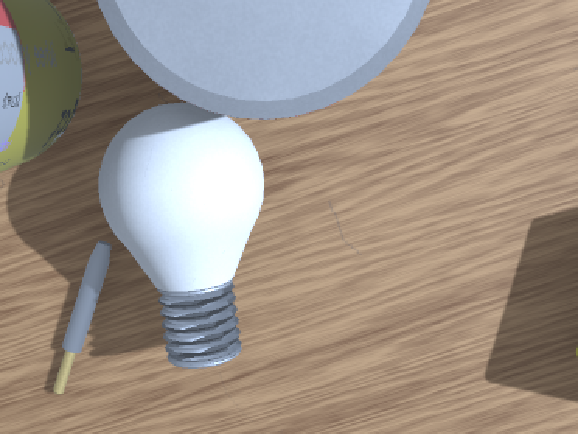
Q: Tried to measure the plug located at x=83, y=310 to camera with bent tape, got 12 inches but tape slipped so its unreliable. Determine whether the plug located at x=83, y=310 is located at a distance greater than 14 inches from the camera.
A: No.
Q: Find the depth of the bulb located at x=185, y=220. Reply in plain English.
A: Seen from the camera, the bulb located at x=185, y=220 lies at a depth of 8.8 inches.
